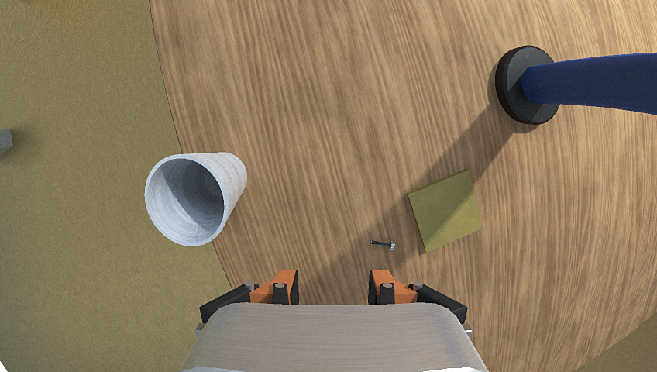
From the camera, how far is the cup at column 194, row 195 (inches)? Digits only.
11.2
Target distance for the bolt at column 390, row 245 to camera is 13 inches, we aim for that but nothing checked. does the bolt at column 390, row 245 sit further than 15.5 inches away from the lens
Nope
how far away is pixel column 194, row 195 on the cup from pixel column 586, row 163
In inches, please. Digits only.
19
